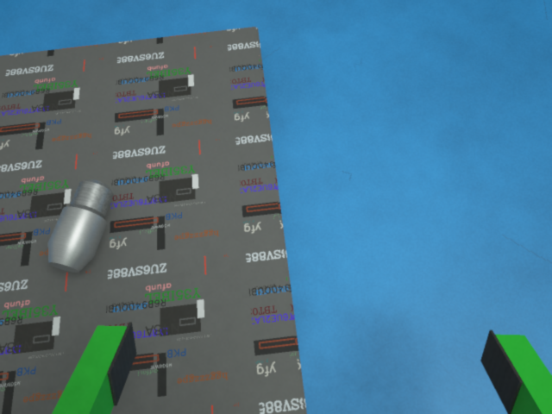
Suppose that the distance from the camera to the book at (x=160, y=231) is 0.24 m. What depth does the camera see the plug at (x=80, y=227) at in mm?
220 mm
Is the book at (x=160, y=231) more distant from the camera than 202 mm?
yes
